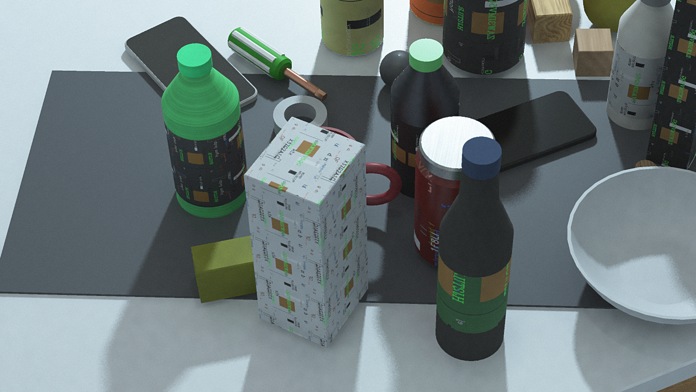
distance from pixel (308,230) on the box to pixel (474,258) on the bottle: 0.133 metres
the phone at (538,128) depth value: 1.405 metres
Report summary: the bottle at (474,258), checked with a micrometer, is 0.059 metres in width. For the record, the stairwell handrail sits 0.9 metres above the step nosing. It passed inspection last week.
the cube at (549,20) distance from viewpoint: 1.493 metres
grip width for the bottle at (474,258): 0.059 metres
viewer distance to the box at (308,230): 1.142 metres
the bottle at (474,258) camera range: 1.14 metres
